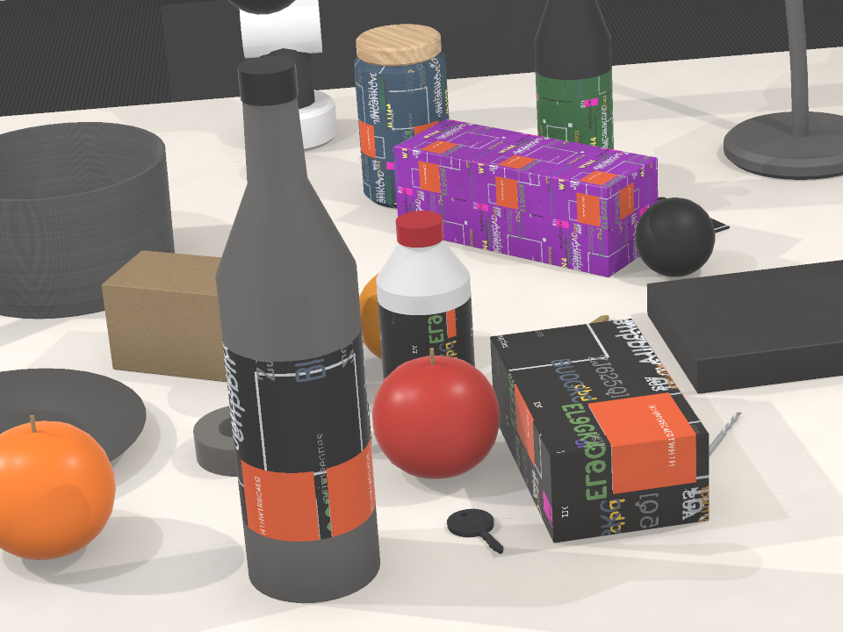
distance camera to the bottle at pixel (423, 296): 51.1 in
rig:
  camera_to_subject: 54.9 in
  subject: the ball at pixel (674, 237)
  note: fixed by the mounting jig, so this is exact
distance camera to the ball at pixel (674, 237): 54.9 in
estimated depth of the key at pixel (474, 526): 44.6 in
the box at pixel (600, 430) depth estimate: 43.9 in
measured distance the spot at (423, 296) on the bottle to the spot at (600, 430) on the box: 6.2 in
